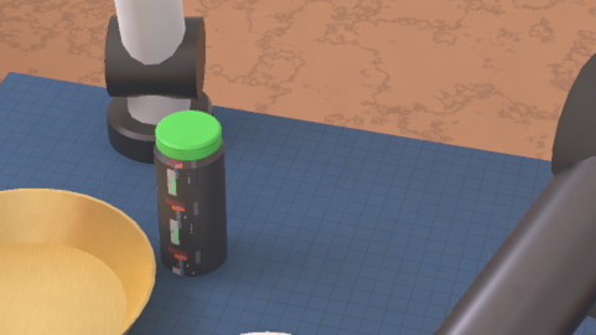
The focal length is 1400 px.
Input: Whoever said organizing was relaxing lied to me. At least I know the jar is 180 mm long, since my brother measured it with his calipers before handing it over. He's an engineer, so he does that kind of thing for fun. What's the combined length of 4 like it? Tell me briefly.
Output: Going by the figure you gave, it's 720 mm.
